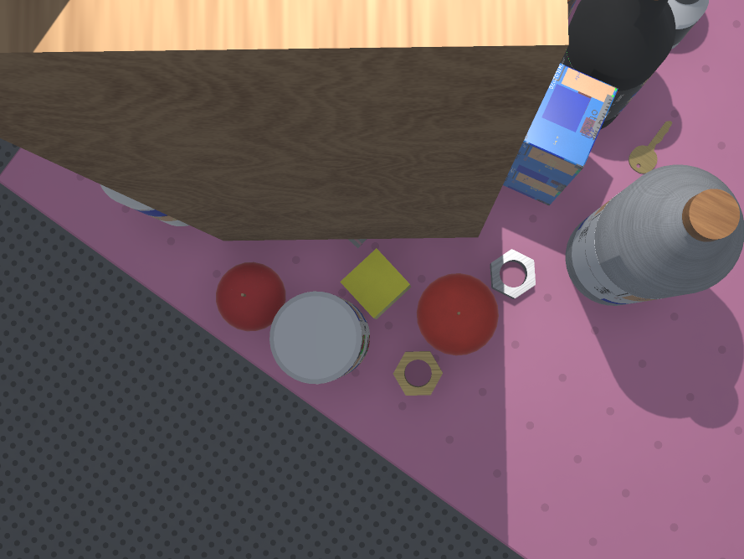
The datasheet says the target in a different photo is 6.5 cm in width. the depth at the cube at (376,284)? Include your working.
True size ~ 4.2 cm
Edge pixels: (358, 300), (393, 267)
Apparent size = sqrt((393 - 358)**2 + (300 - 267)**2) = 48 px
Focal length ~ 940 px
Distance from the camera = focal length * true size / apparent size = 940 * 4.2 / 48 = 82.2 cm
